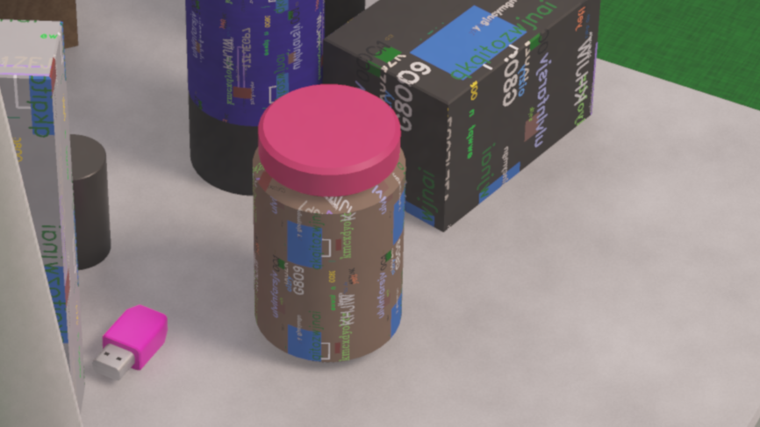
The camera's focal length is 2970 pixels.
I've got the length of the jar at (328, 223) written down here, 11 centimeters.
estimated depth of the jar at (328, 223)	112.2 centimeters.
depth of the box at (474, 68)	121 centimeters.
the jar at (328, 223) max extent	11 centimeters.
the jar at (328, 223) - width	5.8 centimeters.
